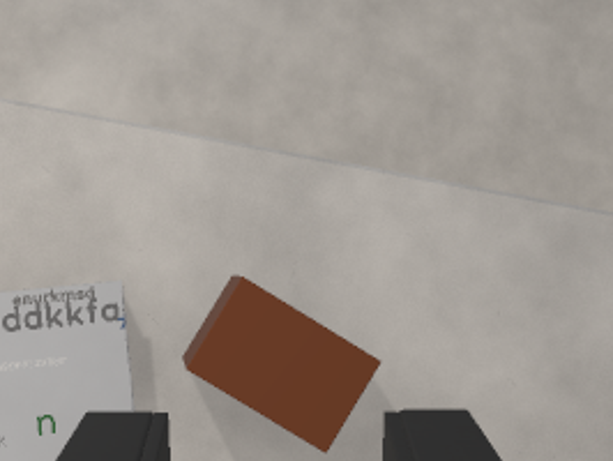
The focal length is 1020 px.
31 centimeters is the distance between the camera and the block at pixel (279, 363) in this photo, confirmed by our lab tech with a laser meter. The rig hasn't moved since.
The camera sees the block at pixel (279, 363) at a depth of 31 centimeters.
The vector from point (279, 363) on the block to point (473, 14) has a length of 81 centimeters.
